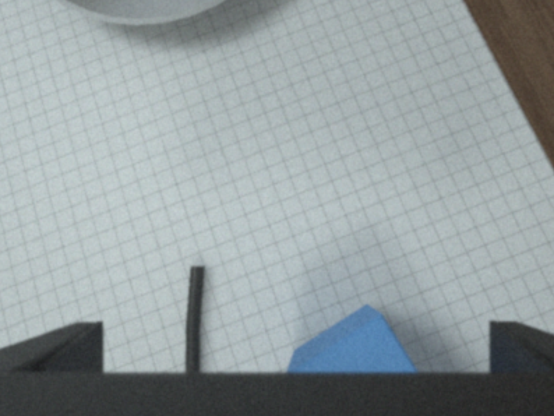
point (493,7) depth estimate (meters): 1.012
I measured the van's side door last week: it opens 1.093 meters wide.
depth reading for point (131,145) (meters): 0.231
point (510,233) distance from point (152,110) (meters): 0.174
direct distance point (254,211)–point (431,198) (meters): 0.08
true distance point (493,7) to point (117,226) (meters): 1.059
